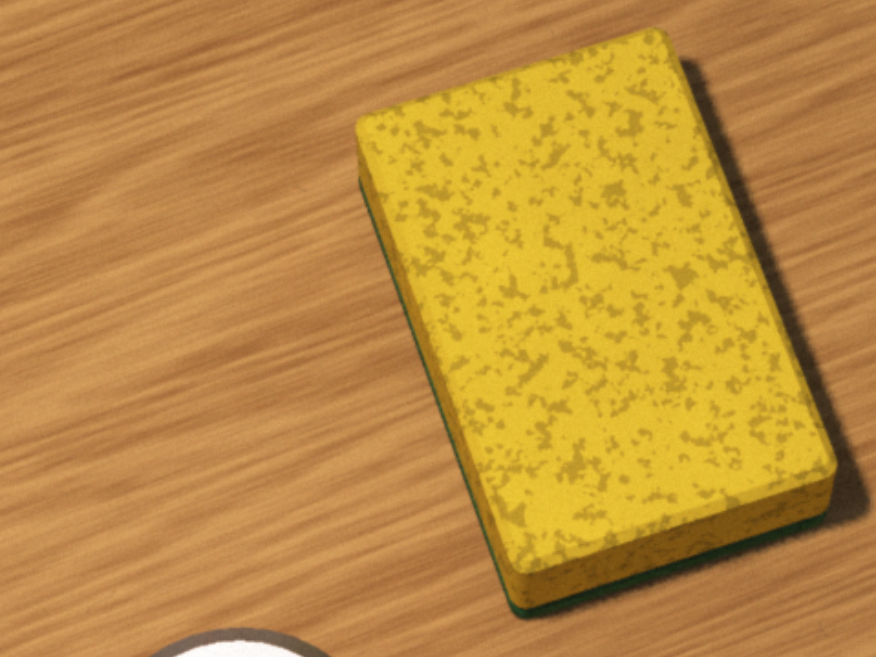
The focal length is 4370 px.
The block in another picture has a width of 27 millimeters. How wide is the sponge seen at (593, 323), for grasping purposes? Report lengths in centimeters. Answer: Close to 7.3 cm.
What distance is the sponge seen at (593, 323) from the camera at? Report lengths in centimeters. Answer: I'd say 90.6 cm.
